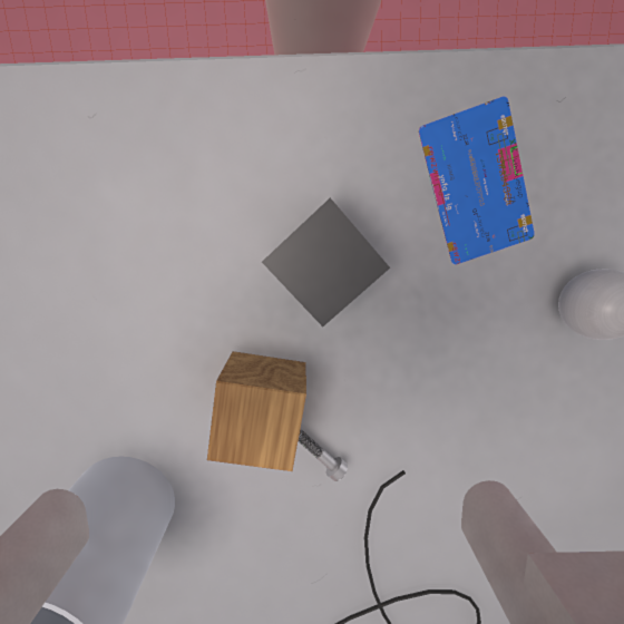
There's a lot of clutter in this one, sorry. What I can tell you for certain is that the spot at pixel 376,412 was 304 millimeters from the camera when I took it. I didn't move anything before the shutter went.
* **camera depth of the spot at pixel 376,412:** 304 millimeters
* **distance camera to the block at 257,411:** 238 millimeters
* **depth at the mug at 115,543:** 240 millimeters
